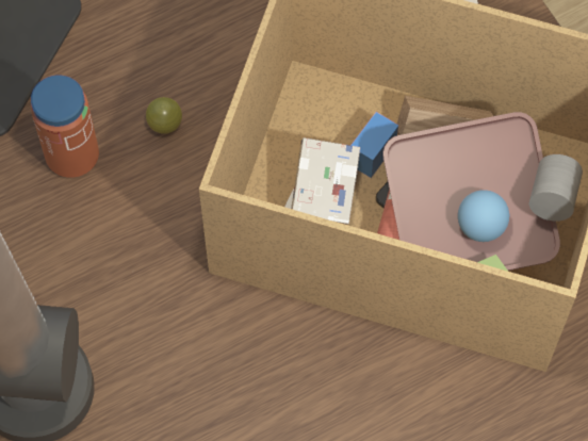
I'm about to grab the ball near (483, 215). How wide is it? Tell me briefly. The width across the ball near (483, 215) works out to 0.05 meters.
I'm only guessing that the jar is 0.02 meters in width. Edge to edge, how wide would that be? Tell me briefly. In reality, the jar is 0.06 meters wide.
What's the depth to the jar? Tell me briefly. In camera coordinates, the jar has a depth of 1.91 meters.
